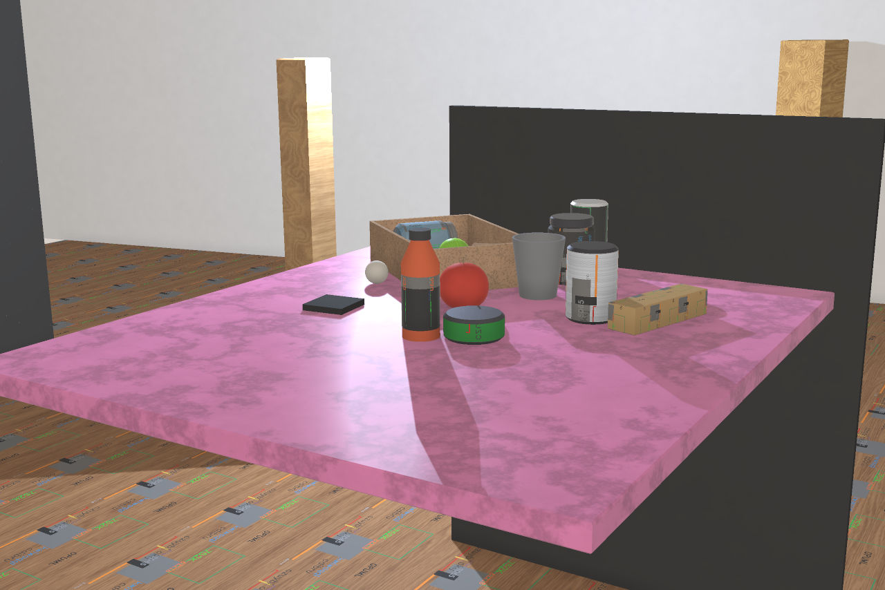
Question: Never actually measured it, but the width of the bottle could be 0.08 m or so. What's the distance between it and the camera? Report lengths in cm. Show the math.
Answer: Real size: about 5.2 cm
Edge pixels: (401, 284), (439, 284)
Apparent size = 439 - 401 = 38 px
Focal length: about 1040 px
Distance from the camera = focal length * real size / apparent size = 1040 * 5.2 / 38 = 142.3 cm
